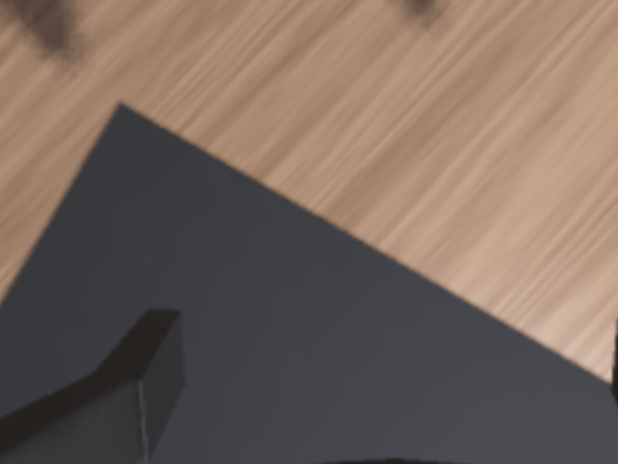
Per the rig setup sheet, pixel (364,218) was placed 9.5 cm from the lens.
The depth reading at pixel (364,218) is 9.5 cm.
